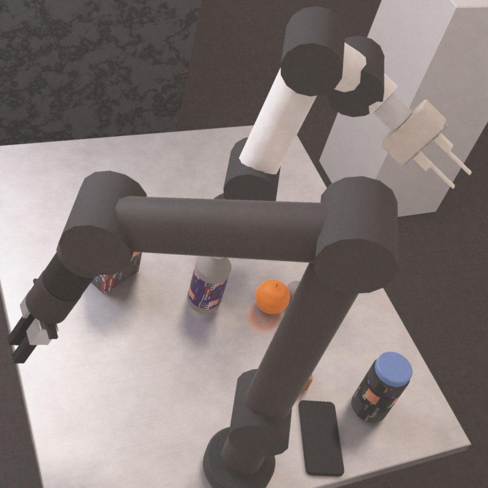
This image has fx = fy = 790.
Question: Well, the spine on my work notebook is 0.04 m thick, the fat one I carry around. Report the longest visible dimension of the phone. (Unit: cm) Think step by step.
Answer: Depth ≈ 140.2 cm
Opposite edges: (317, 401), (325, 475)
Size in pixels = √((325 - 317)² + (475 - 401)²) = 74 px
Actual size = depth × size in pixels / focal length = 140.2 × 74 / 790 = 13.1 cm
